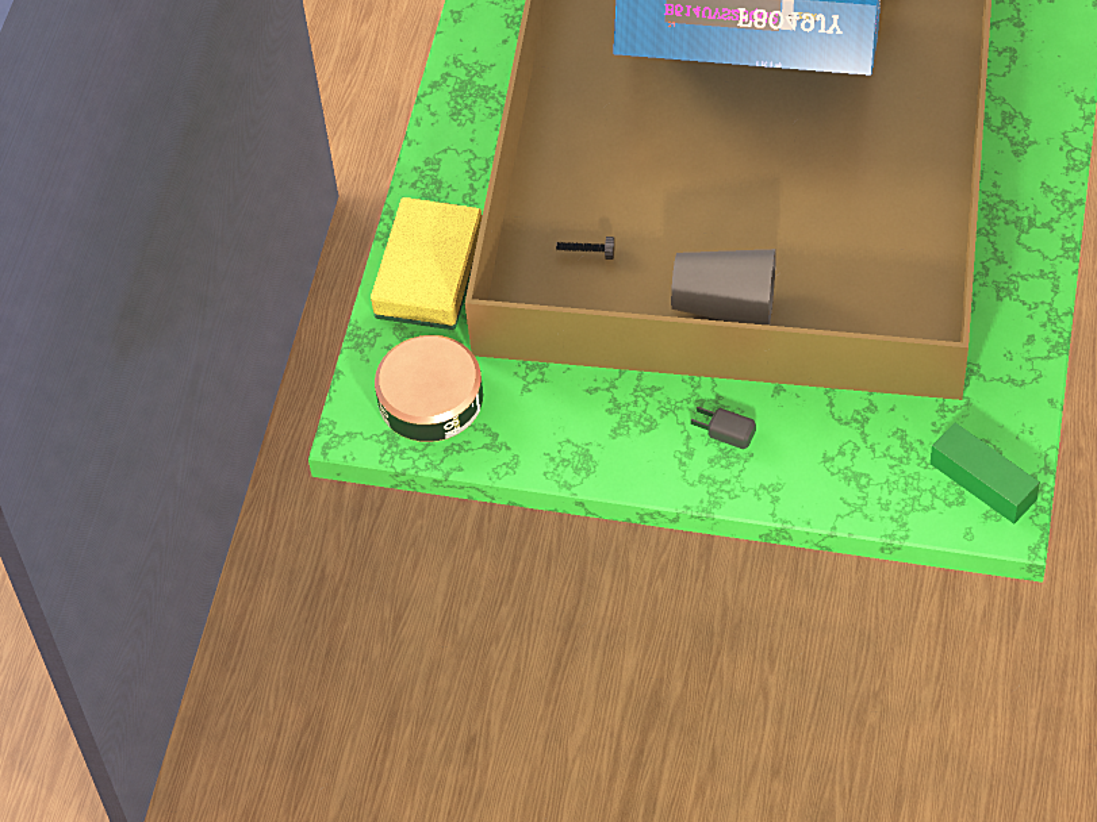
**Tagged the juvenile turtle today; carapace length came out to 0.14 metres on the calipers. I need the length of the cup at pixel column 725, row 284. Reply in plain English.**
Probably 0.08 metres.

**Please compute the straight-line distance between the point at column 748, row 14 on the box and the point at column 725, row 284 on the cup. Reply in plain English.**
Somewhere around 0.24 metres.

